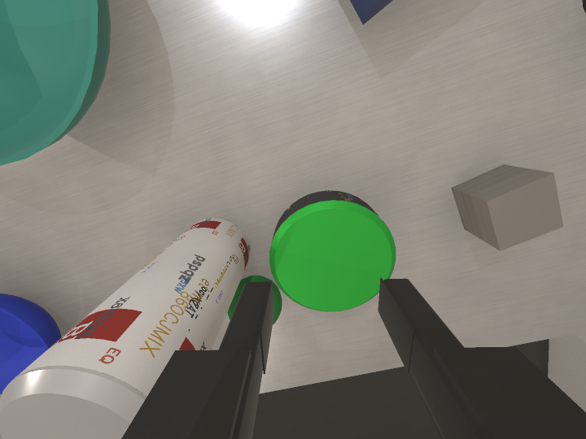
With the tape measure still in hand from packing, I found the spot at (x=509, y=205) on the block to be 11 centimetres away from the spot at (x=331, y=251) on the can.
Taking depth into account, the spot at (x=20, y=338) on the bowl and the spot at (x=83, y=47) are 28 centimetres apart.
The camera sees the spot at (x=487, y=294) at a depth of 21 centimetres.
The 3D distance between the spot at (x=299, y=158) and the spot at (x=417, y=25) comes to 11 centimetres.
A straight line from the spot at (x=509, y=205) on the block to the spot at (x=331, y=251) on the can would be 11 centimetres long.
